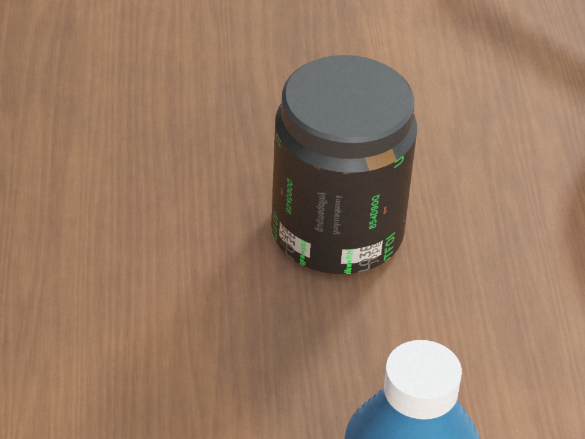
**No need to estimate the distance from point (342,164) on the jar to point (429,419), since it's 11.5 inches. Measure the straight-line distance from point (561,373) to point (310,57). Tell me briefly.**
15.1 inches

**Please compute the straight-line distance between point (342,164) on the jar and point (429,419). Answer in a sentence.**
I'll go with the given 11.5 inches.

